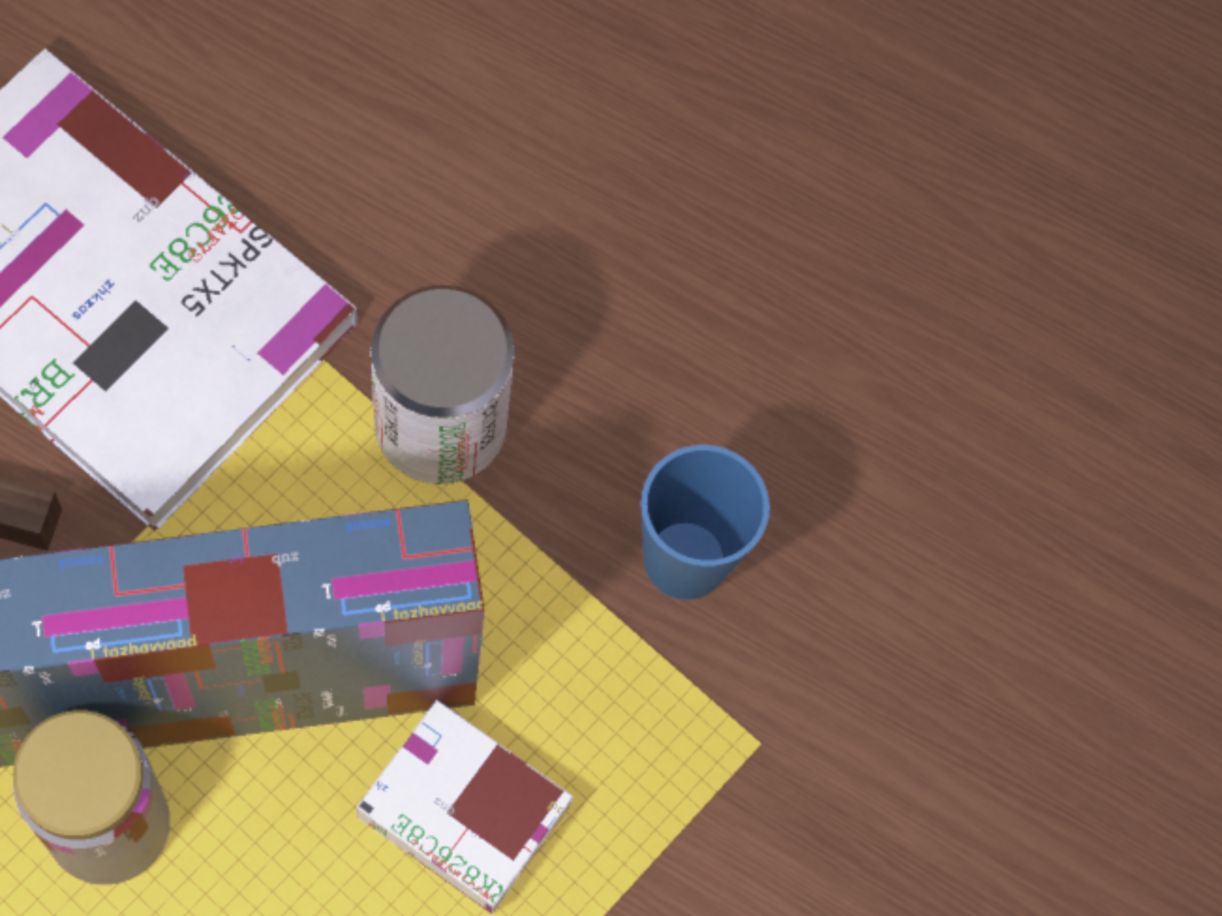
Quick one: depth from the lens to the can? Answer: 1.23 meters
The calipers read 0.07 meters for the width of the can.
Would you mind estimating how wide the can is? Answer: 0.07 meters
